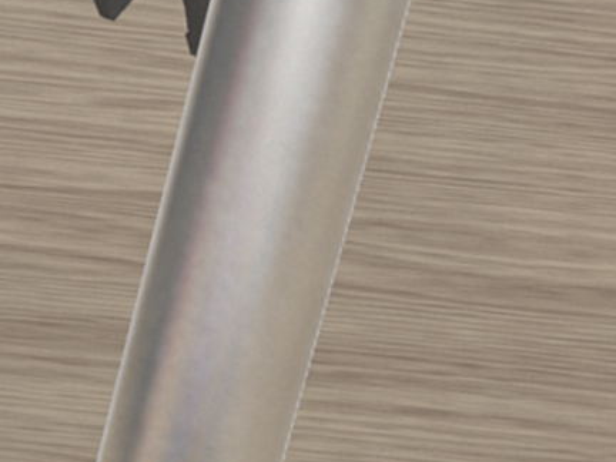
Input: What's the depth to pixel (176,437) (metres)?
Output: Estimated at 1.65 metres.
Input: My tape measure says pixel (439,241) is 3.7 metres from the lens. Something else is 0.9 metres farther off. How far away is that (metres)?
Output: Going by the figure you gave, it's 4.6 metres.
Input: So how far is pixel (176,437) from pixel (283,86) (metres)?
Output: Straight line: 0.18 metres.
